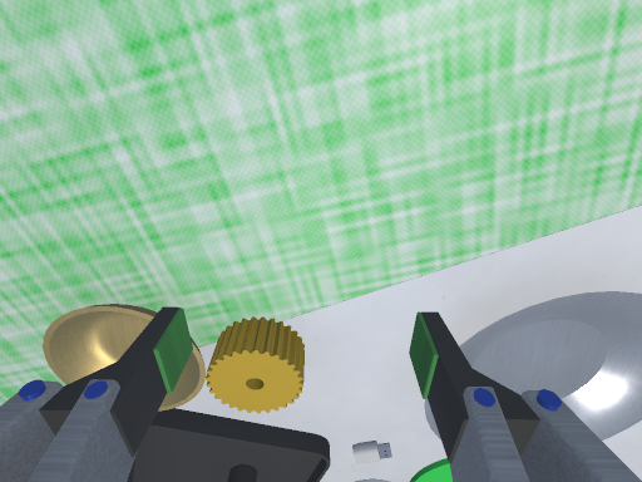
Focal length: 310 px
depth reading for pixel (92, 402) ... 0.07 meters
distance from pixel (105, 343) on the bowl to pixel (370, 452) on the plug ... 0.191 meters
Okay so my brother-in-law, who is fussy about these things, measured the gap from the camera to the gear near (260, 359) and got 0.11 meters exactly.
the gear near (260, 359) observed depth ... 0.11 meters
